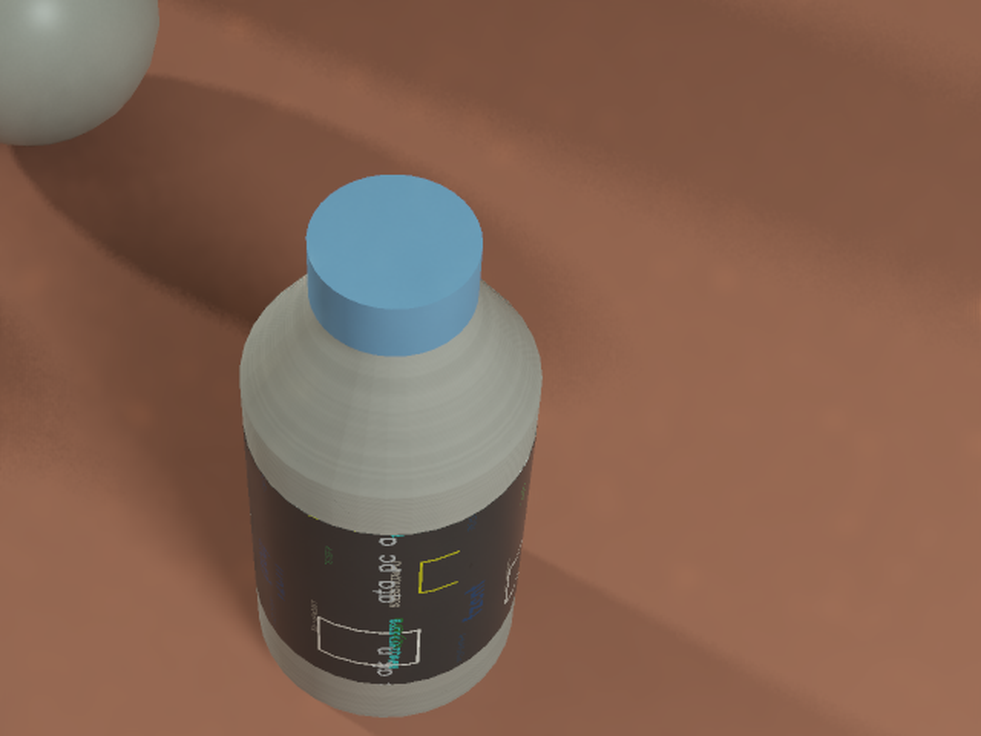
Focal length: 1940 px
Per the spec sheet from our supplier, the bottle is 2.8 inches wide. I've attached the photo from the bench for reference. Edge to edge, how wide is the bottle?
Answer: 2.8 inches.
